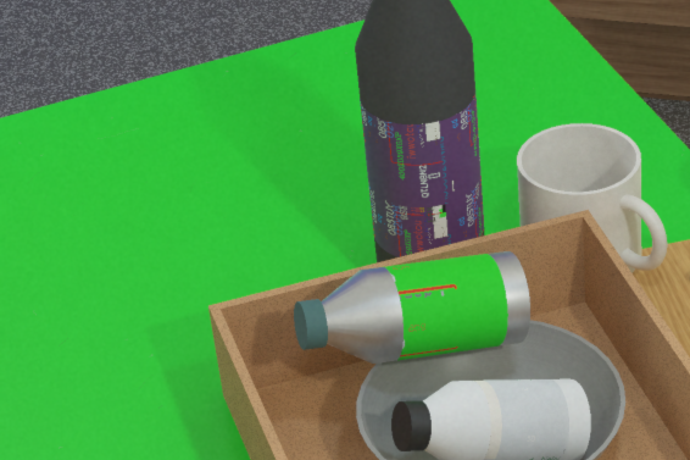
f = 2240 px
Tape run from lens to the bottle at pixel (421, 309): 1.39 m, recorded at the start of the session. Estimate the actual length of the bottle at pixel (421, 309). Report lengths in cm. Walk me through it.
Distance ≈ 139.0 cm (your figure)
Edges: (296, 327), (529, 293)
Size in the image = √((529 − 296)² + (327 − 293)²) = 235 px
Real size = distance × size in the image ÷ focal length = 139.0 × 235 ÷ 2240 = 14.6 cm
